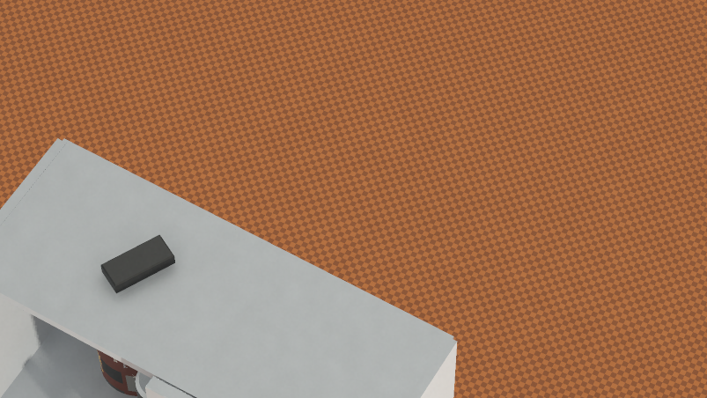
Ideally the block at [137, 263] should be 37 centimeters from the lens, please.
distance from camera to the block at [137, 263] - 222 centimeters
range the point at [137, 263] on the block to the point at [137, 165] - 174 centimeters
